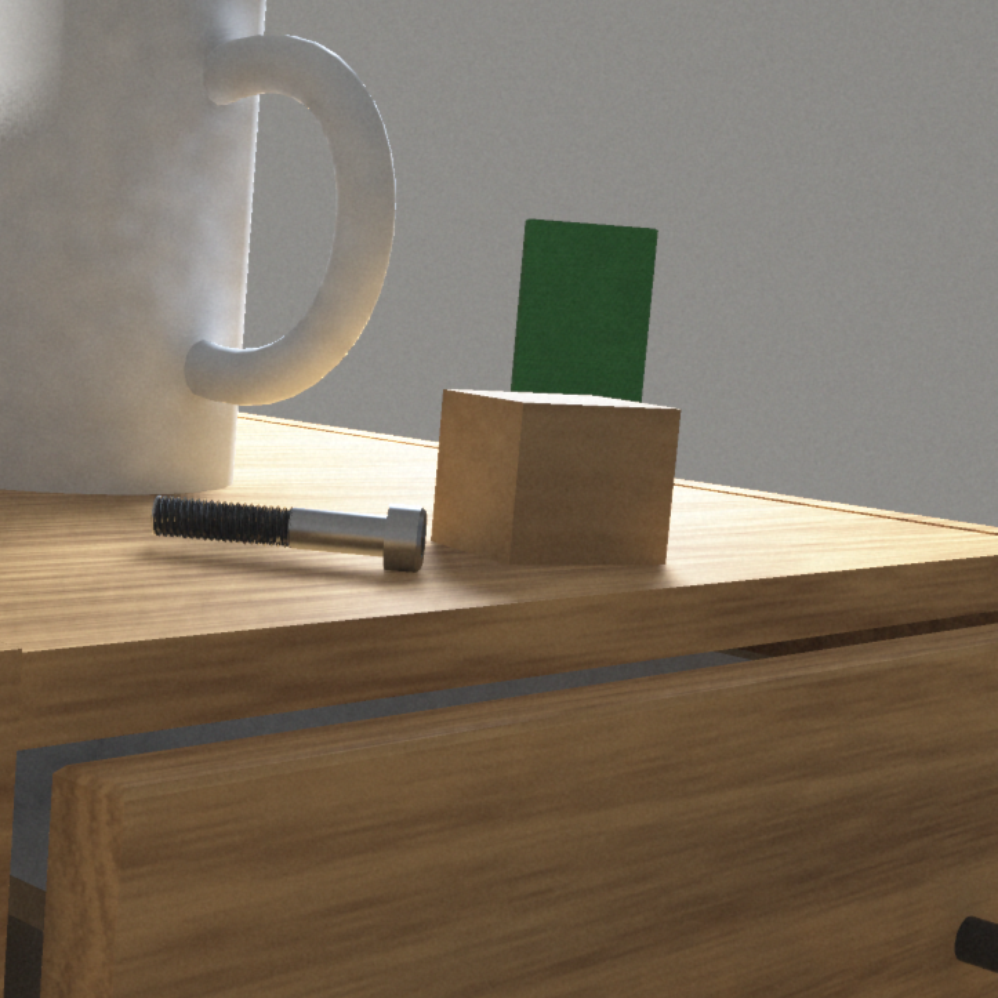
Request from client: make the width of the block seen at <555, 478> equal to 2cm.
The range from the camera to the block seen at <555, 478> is 28.4cm.
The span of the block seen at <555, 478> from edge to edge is 2.5cm.
